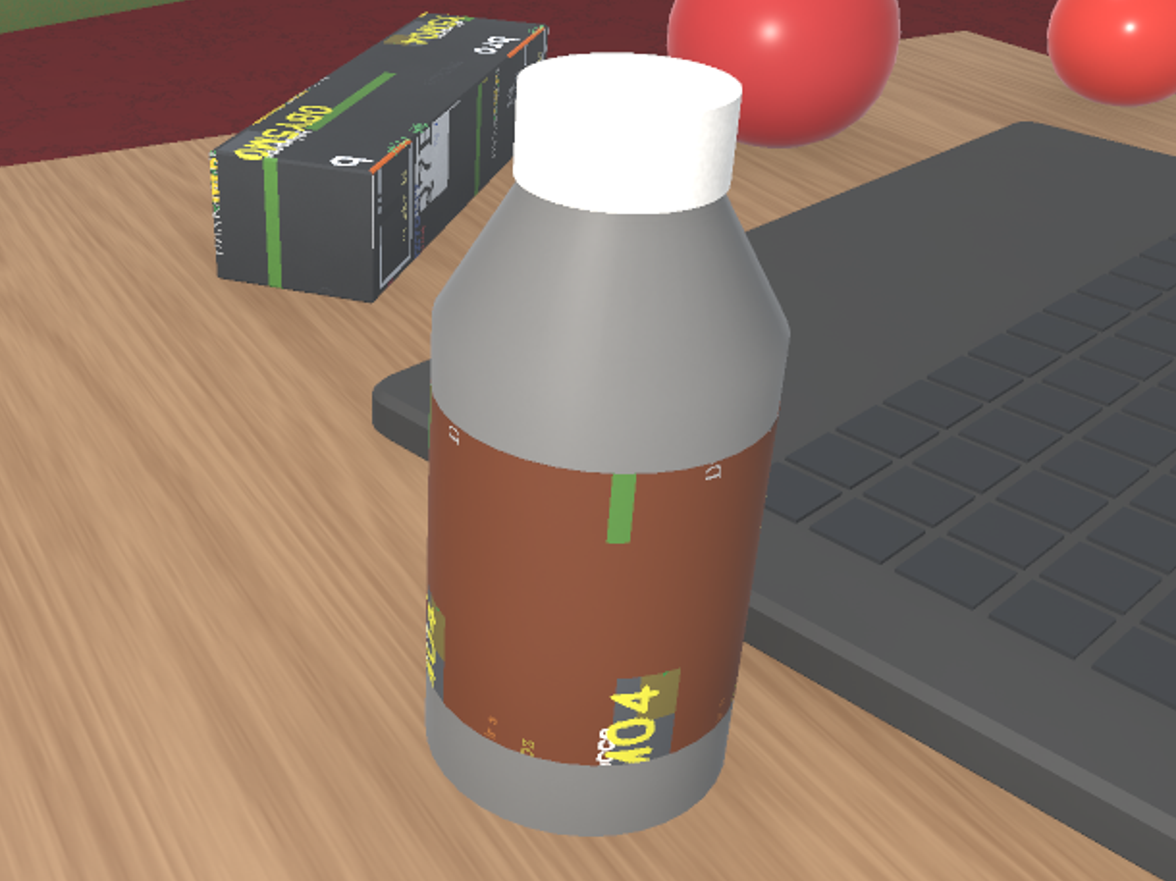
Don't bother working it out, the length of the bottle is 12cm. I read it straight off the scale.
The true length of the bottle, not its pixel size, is 12cm.
